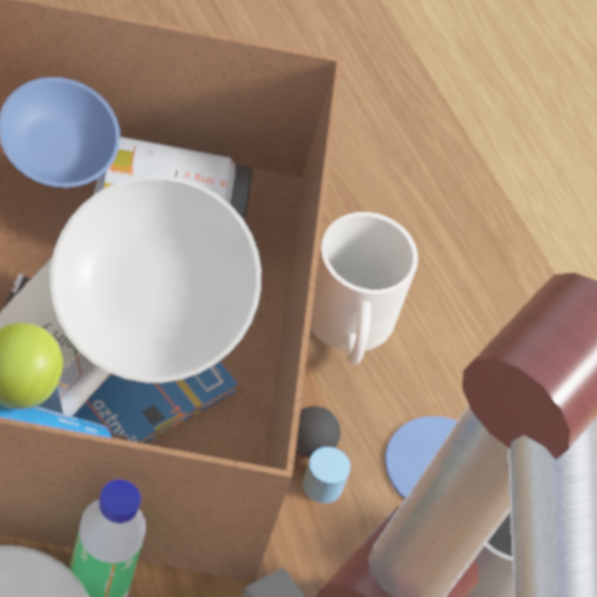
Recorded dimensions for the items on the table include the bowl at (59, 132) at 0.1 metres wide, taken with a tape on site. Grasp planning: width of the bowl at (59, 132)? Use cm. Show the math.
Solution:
Physical span ≈ 10.0 cm (from the question)
There's nothing to calculate: the width is 10.0 cm.
